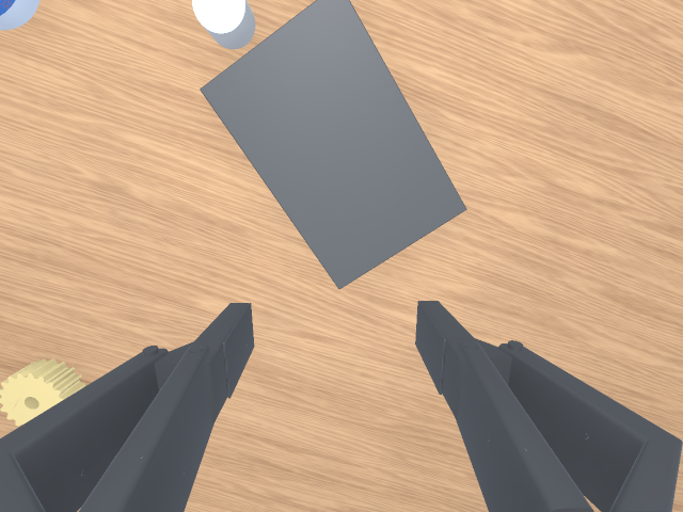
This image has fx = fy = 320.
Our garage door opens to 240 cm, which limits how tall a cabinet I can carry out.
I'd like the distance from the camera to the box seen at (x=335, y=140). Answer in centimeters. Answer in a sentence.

It's roughly 22 cm from the lens.

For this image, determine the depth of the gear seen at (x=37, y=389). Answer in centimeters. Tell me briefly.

28 cm.

